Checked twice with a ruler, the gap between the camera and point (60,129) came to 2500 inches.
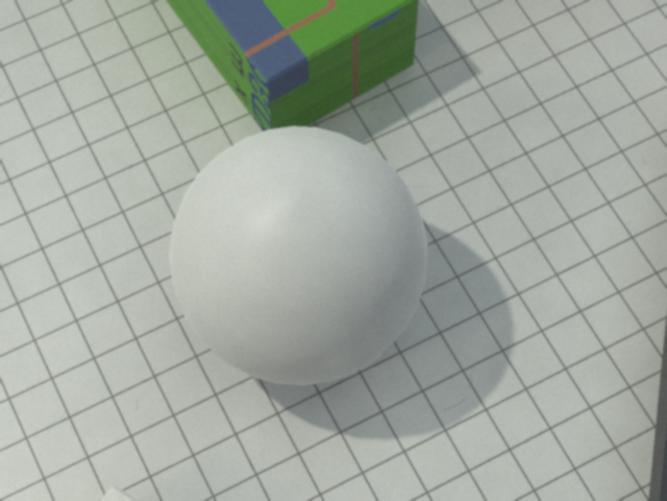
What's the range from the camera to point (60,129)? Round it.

That 2500 inches doesn't fit this picture. I'd estimate 16 inches.

